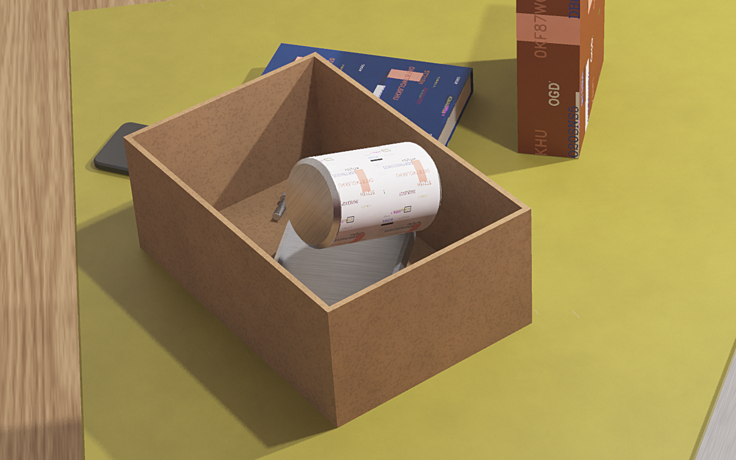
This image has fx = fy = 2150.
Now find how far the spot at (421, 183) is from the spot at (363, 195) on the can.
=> Approximately 0.06 m.
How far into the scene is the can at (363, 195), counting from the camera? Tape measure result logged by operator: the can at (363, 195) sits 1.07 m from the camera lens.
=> 1.07 m.
